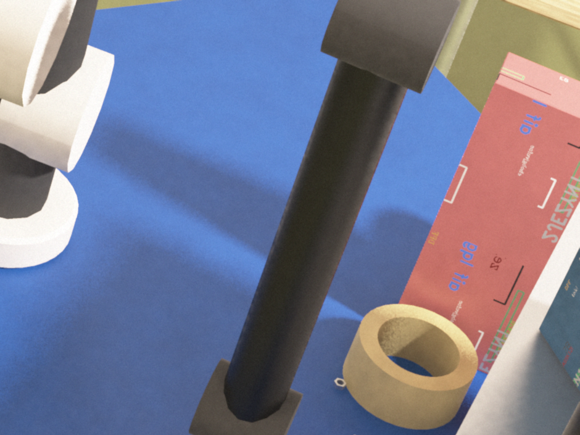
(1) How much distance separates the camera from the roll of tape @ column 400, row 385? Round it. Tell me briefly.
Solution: Roughly 1.8m from the viewpoint.
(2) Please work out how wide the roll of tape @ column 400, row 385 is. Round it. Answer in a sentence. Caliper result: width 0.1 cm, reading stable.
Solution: 0.1 cm can't be right. It looks like about 0.1m.
